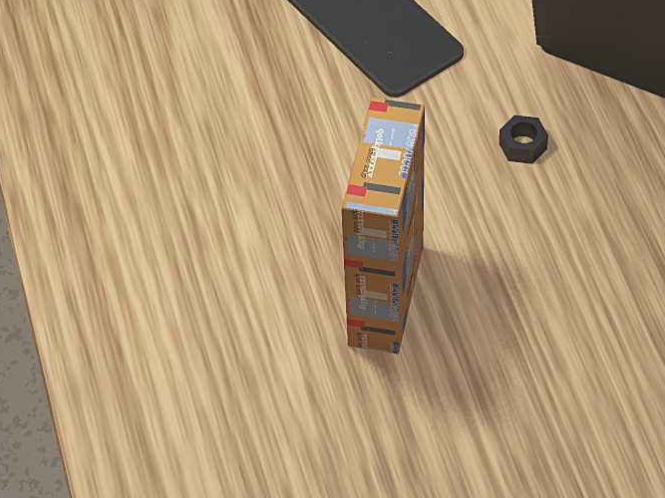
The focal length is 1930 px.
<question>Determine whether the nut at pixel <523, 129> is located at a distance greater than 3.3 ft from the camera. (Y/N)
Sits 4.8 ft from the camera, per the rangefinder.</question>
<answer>Y.</answer>
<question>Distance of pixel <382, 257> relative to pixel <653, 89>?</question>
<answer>1.1 ft.</answer>
